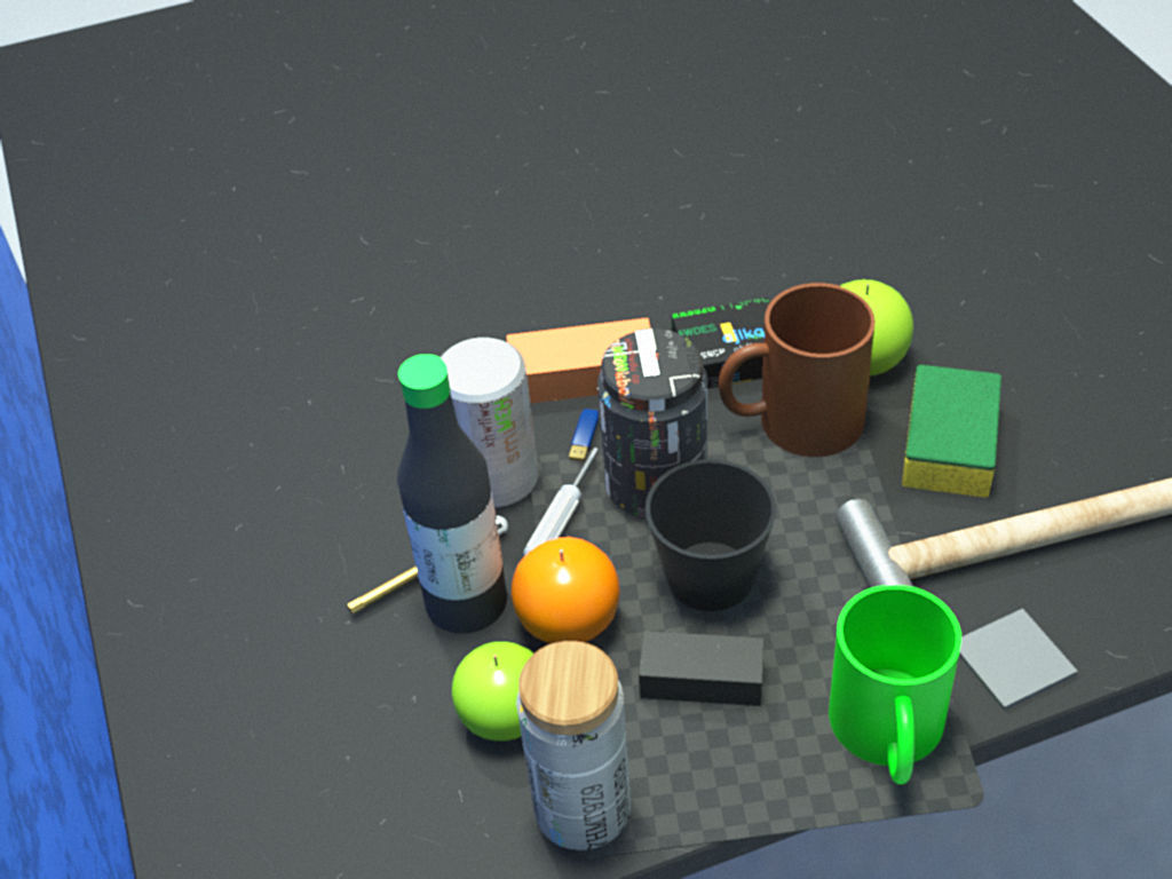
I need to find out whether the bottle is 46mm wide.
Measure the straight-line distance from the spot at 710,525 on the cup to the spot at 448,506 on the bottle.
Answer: Approximately 221mm.
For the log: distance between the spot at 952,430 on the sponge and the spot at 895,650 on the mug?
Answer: 202mm
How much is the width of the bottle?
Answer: 58mm wide.
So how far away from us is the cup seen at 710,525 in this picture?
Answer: Somewhere near 1111mm.
